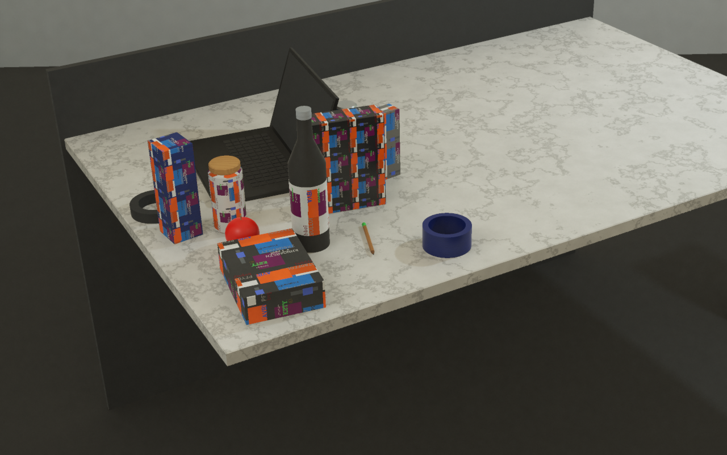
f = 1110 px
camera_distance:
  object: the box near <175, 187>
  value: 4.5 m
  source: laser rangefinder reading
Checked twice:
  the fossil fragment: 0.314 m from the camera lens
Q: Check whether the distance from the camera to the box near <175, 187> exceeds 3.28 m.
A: yes
